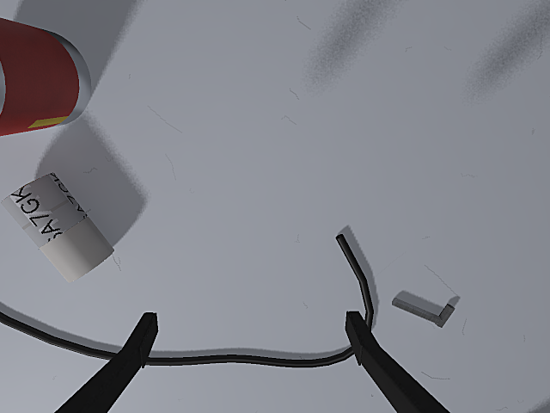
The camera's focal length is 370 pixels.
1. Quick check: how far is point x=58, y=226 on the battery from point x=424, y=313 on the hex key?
245 millimetres
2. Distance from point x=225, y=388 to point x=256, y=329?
59 millimetres
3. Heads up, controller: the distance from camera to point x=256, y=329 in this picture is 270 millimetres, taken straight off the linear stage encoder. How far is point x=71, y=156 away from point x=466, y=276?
274 millimetres
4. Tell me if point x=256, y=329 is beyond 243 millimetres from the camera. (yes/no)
Yes
